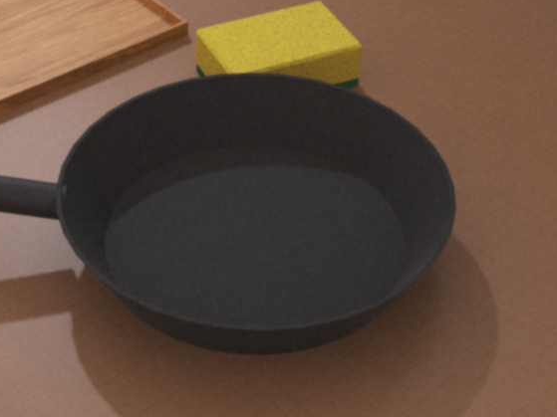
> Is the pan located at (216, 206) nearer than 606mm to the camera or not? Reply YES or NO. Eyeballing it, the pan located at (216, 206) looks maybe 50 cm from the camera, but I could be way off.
NO
